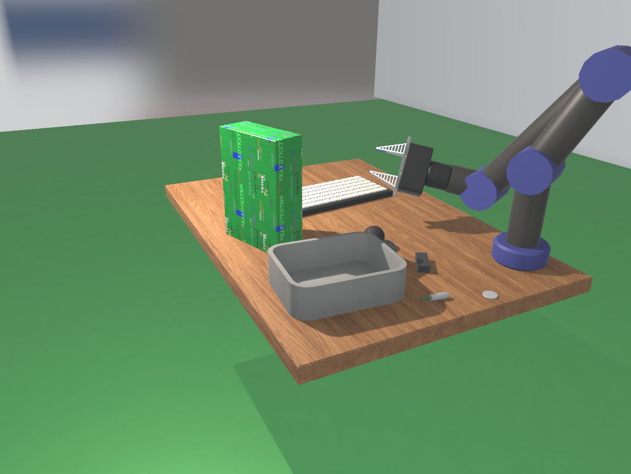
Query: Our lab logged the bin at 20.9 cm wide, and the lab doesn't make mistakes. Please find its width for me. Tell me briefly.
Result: 20.9 cm wide.
